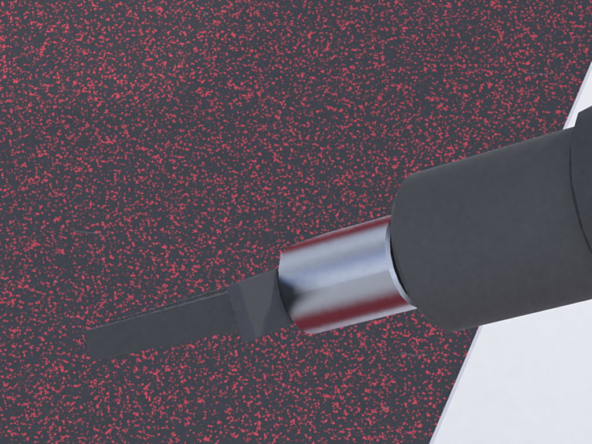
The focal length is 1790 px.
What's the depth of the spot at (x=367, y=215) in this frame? about 64.4 inches
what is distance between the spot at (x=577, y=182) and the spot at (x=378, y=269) about 3.2 inches
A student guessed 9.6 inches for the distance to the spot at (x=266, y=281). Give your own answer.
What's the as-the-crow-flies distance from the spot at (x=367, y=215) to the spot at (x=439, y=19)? about 9 inches
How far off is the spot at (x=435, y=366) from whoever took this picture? about 61.4 inches
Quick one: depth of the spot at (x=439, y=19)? about 68.5 inches
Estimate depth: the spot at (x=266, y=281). about 24.8 inches
